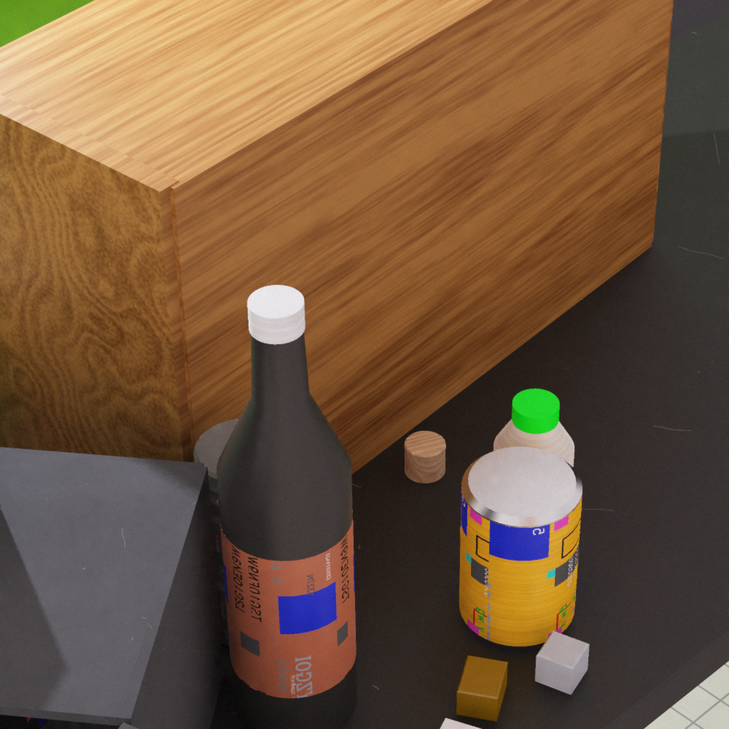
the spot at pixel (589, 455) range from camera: 1.461m
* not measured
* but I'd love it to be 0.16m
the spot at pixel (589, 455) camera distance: 1.461m
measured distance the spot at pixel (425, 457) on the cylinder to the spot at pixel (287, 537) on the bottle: 0.289m
